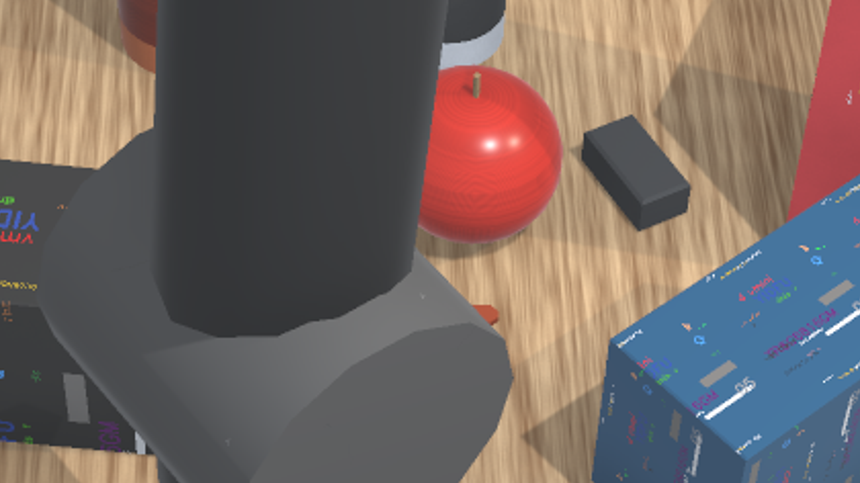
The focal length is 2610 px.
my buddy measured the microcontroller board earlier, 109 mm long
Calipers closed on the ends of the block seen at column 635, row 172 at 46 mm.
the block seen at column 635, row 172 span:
46 mm.
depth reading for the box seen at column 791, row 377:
857 mm.
